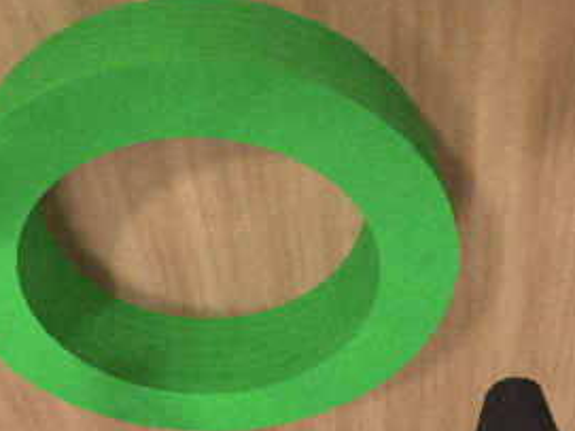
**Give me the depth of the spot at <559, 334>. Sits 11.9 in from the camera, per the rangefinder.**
11.9 in, going by the figure you gave.

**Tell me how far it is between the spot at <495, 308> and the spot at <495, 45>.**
Straight line: 4.2 in.

